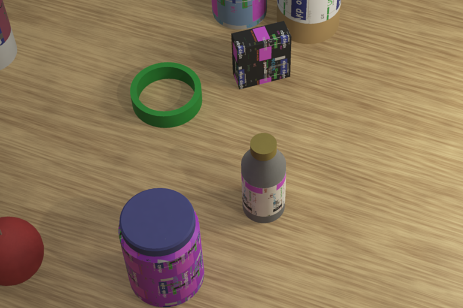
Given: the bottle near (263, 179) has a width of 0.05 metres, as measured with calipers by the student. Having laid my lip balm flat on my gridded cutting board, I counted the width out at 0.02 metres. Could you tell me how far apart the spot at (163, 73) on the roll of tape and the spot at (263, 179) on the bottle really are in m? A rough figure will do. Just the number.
0.27
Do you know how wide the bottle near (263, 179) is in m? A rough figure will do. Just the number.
0.05
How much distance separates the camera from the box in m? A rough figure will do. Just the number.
1.22
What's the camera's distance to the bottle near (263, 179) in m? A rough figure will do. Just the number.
1.07
